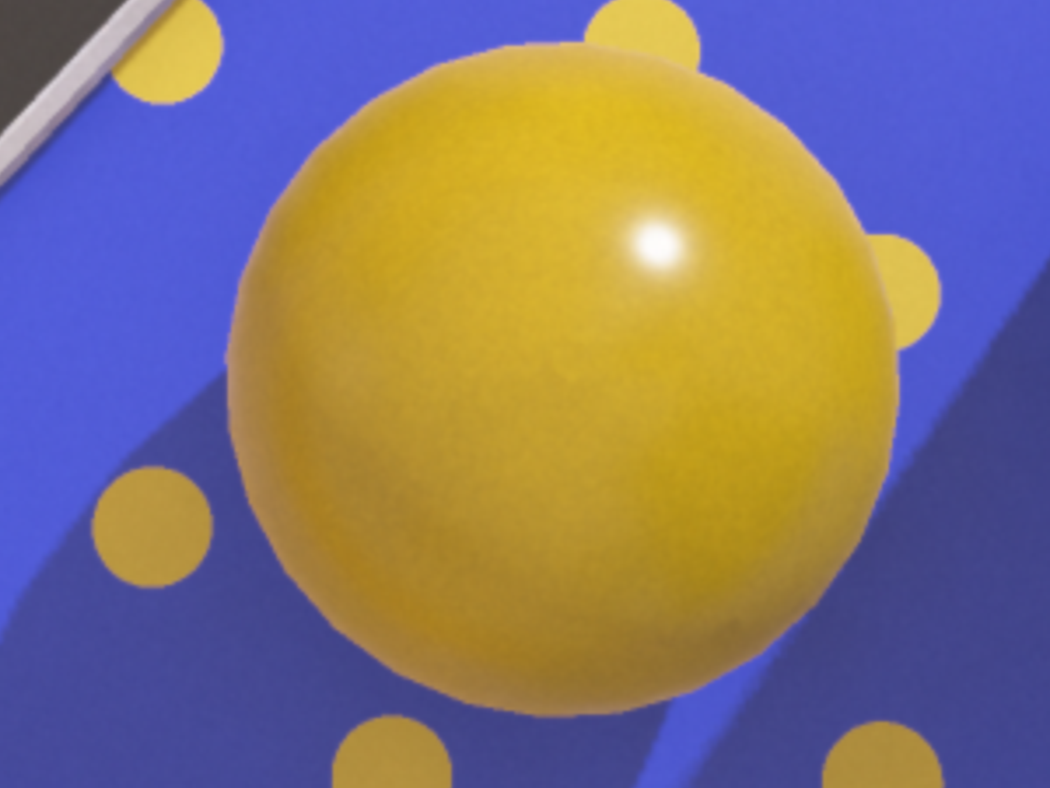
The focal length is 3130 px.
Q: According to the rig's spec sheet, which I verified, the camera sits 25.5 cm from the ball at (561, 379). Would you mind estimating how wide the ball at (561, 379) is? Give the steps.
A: Depth = 25.5 cm (given)
Edge pixels: (229, 379), (897, 379)
Apparent size = 897 - 229 = 668 px
True size = depth * apparent size / focal length = 25.5 * 668 / 3130 = 5.4 cm
